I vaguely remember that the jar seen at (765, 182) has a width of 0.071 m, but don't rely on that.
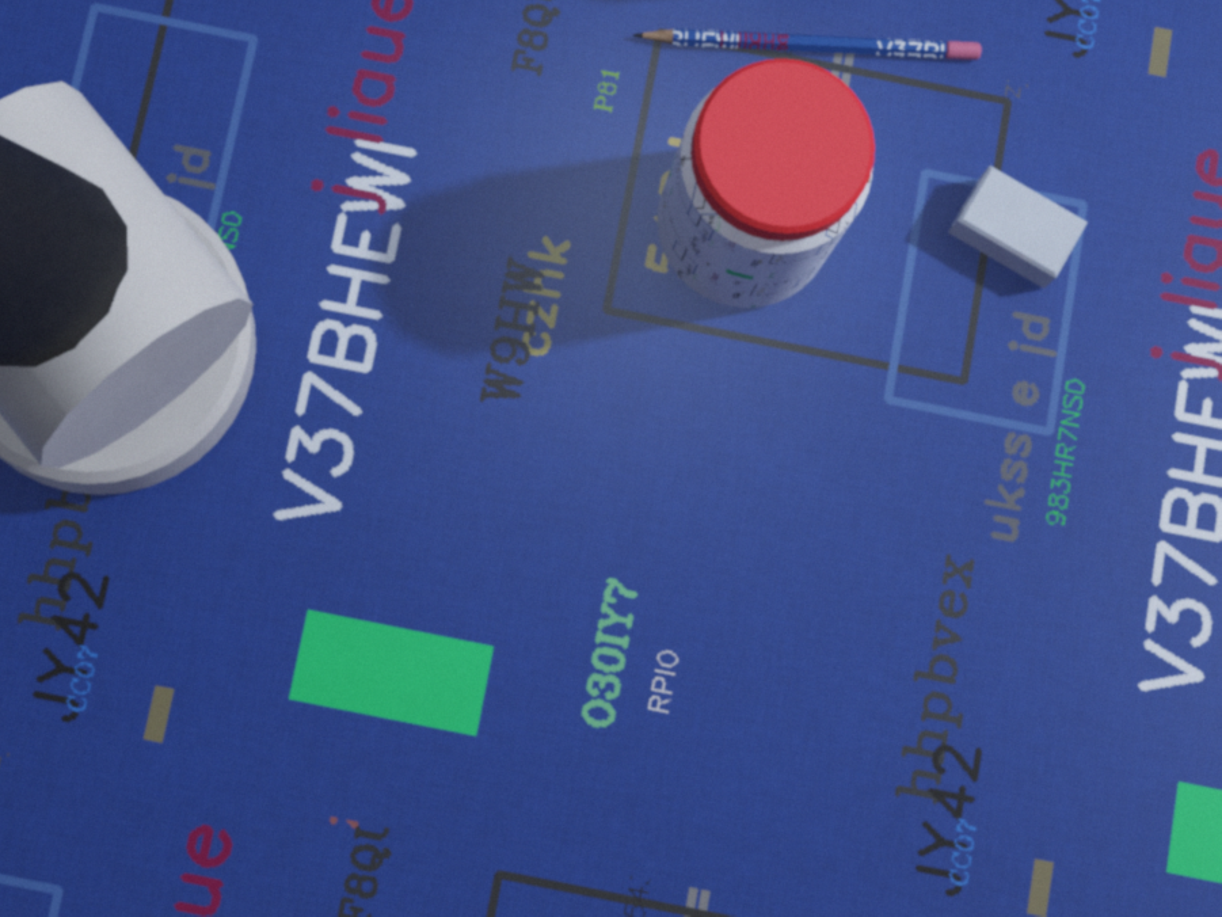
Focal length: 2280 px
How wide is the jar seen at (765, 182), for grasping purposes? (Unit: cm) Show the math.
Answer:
Distance from the camera ~ 84.2 cm
Edges: (684, 130), (841, 234)
Size in pixels = sqrt((841 - 684)**2 + (234 - 130)**2) = 188 px
Physical size = distance from the camera * size in pixels / focal length = 84.2 * 188 / 2280 = 6.9 cm
